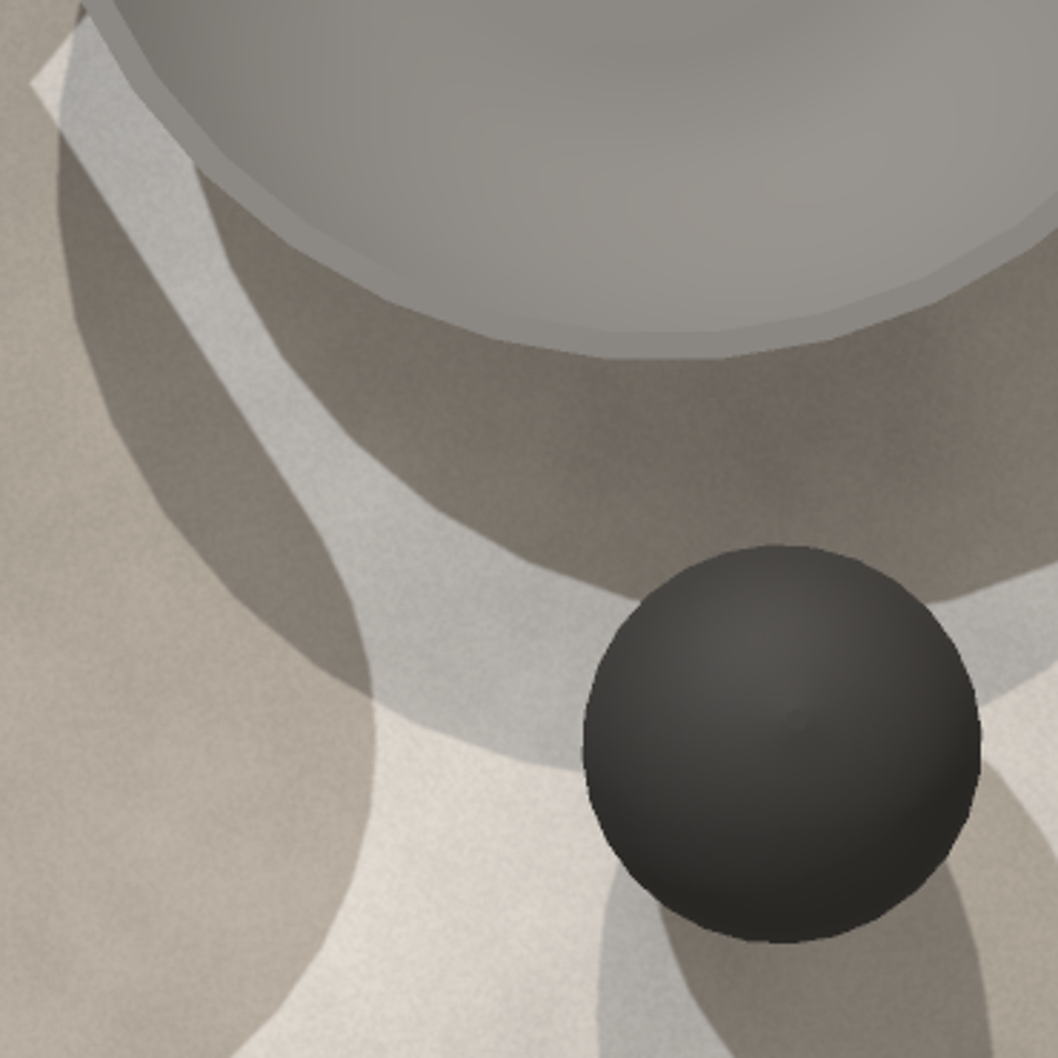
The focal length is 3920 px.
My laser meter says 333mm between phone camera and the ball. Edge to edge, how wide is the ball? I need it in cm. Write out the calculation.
Depth ≈ 33.3 cm, as given
Edge pixels: (584, 743), (979, 743)
Size in the image = 979 − 584 = 395 px
Real size = depth × size in the image / focal length = 33.3 × 395 / 3920 = 3.4 cm
